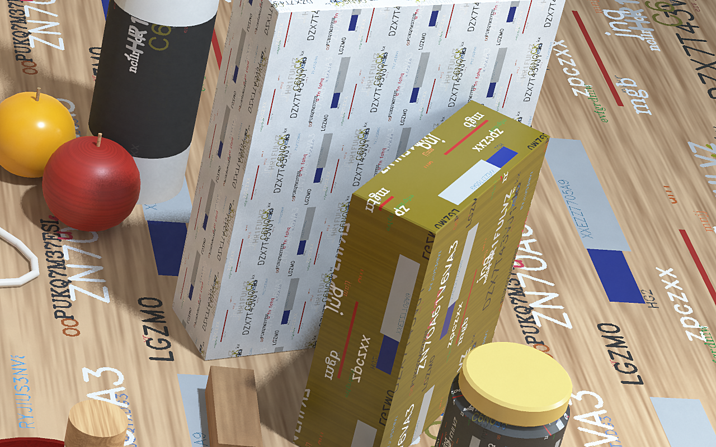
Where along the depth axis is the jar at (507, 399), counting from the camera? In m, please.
1.58 meters
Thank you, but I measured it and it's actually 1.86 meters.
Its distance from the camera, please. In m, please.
1.86 meters
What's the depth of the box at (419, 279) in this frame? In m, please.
1.91 meters
